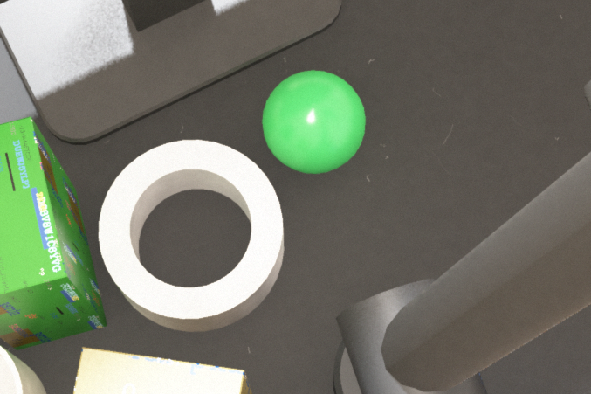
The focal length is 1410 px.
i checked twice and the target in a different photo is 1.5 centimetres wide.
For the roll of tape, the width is 11 centimetres.
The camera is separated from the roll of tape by 90 centimetres.
